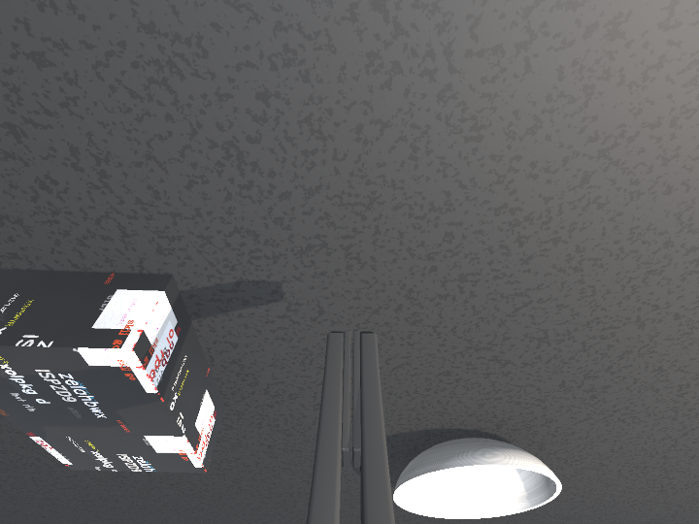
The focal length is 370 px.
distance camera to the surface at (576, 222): 13.8 cm
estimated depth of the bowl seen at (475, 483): 29.6 cm
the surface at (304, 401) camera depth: 23 cm
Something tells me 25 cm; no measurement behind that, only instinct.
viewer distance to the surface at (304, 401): 23 cm
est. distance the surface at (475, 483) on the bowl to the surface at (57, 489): 38.1 cm
